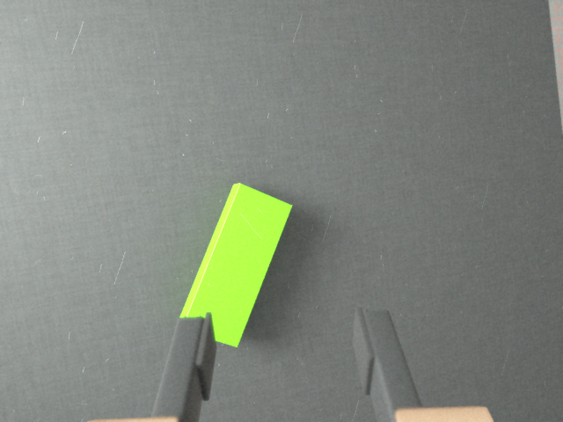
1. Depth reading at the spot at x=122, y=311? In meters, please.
About 0.331 m
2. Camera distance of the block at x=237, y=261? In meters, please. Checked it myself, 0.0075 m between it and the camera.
About 0.326 m, going by the photo. Is 0.0075 m a typo?
